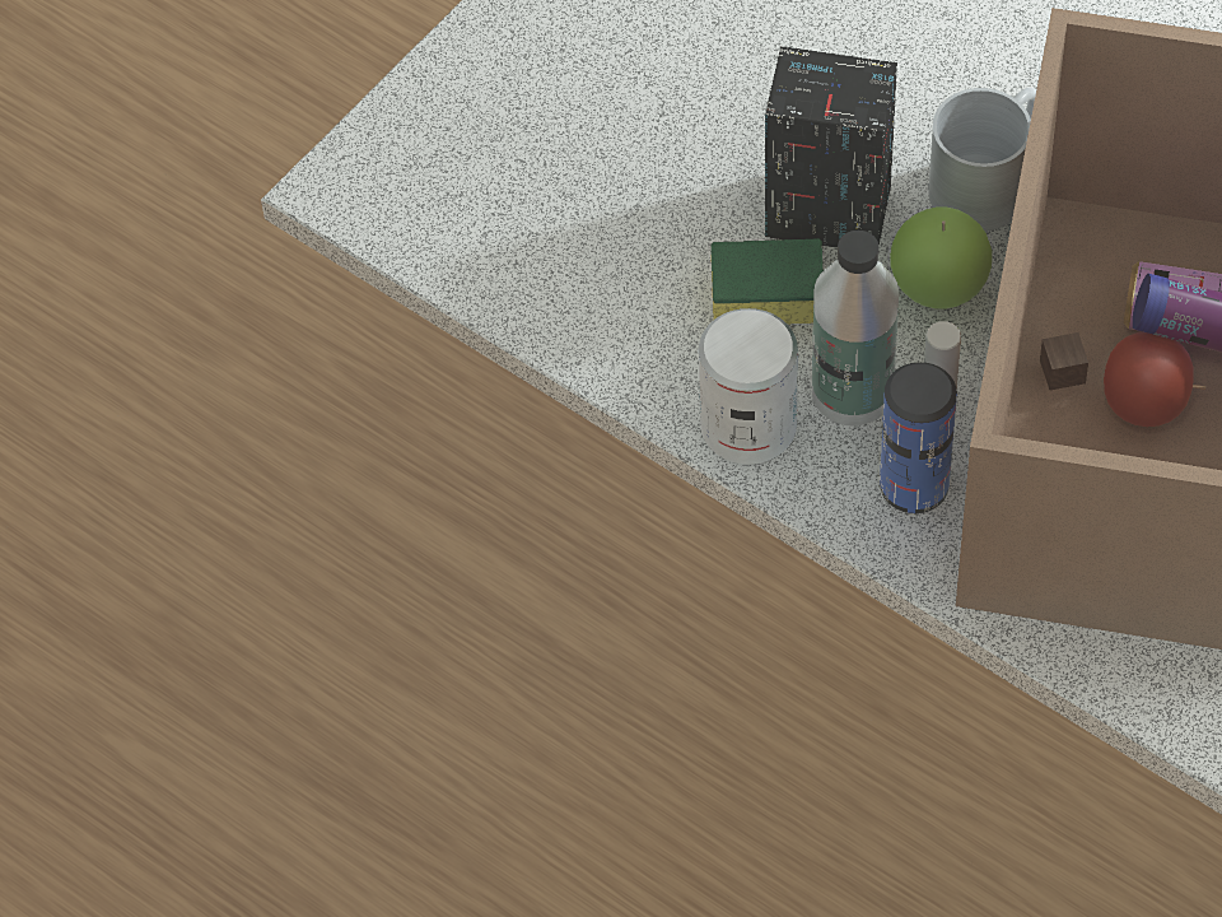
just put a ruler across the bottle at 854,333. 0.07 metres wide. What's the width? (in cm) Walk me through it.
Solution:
Physical size ≈ 7.0 cm (as stated)
There's nothing to calculate: the width is 7.0 cm.
